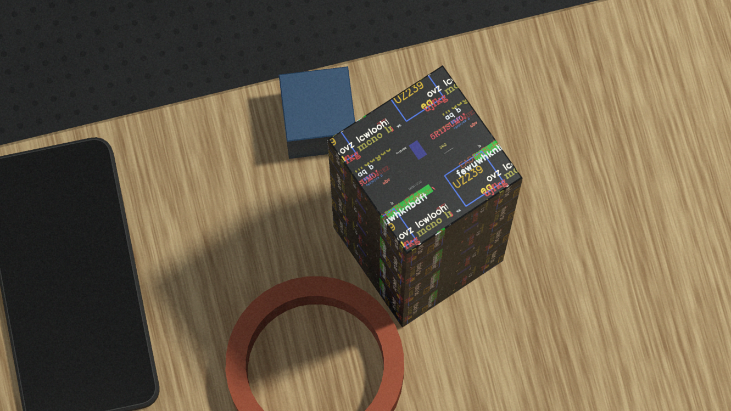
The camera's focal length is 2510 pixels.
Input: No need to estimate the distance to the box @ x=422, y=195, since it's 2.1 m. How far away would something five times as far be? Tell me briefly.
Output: It works out to 10.5 m.
